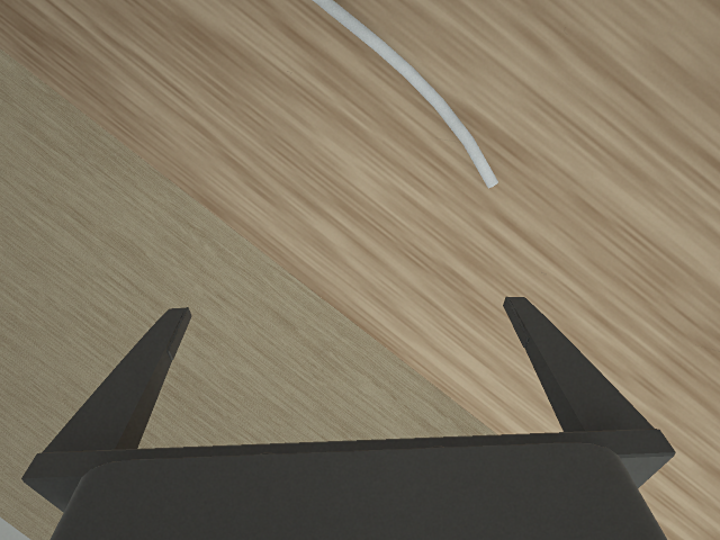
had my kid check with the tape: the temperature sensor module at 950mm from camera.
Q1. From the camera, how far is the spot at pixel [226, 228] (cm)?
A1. 138.2 cm

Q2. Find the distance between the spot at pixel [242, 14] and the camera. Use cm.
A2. 22.3 cm

